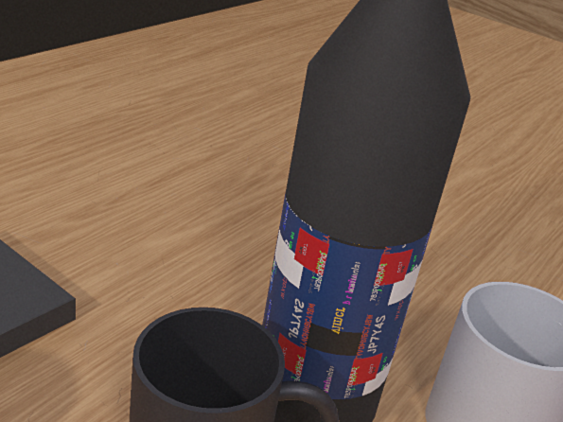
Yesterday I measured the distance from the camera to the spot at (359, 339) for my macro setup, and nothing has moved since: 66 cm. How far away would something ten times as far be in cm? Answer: 660cm.
